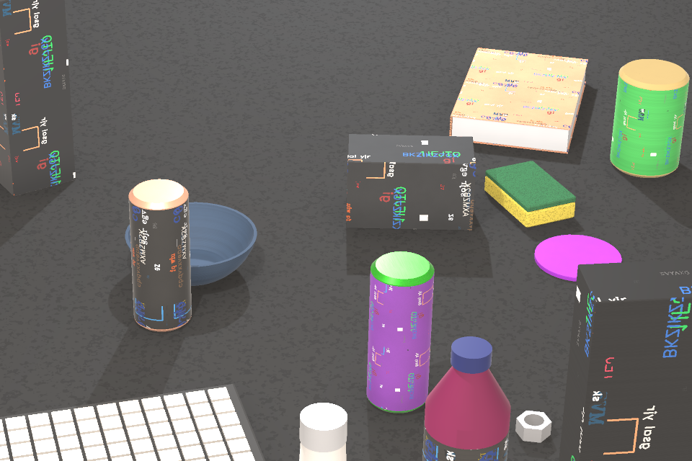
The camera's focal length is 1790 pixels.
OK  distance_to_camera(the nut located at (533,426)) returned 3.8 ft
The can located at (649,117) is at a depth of 4.8 ft.
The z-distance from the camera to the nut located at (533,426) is 3.8 ft.
